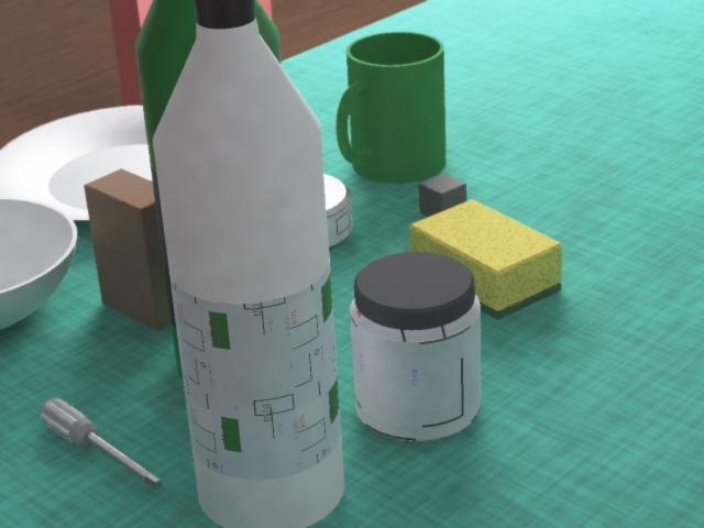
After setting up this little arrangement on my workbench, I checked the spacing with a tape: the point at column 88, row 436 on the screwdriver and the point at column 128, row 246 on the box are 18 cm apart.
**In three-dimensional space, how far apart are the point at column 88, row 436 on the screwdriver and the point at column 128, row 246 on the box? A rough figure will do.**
According to the information above, 18 cm.

